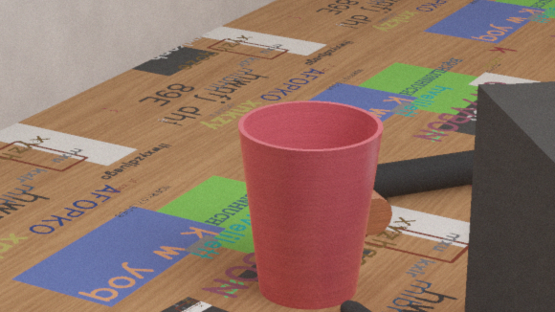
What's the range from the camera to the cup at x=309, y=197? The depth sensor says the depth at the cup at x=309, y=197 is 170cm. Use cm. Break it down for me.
Distance from the camera ~ 170.0 cm (from the question)
So the depth is 170.0 cm.
